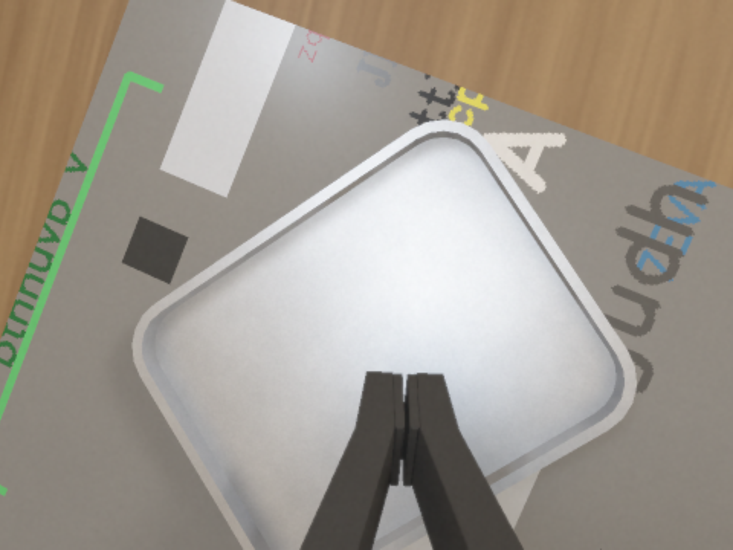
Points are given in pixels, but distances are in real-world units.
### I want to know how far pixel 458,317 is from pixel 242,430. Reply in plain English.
I get 7.8 centimeters.

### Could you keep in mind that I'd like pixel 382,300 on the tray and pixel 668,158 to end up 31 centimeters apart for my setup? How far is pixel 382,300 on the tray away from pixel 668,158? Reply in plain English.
Roughly 9.4 centimeters in a straight line.

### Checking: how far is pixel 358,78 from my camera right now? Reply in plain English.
It's roughly 18.5 centimeters from the lens.

